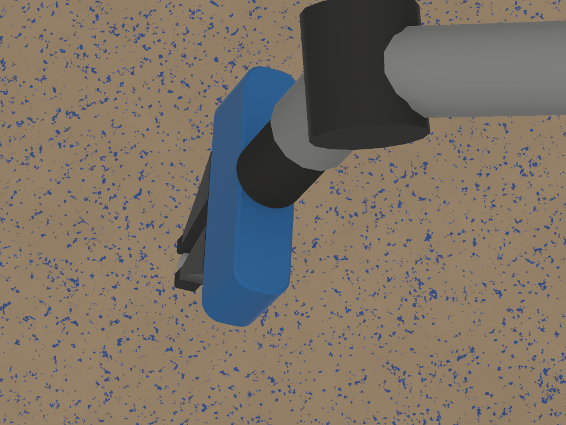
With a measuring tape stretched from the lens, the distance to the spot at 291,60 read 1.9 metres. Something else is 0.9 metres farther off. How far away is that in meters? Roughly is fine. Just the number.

2.8

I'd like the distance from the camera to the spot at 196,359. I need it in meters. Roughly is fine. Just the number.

1.9

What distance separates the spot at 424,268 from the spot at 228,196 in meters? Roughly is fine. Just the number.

0.3

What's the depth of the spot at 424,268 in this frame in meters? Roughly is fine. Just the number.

1.9

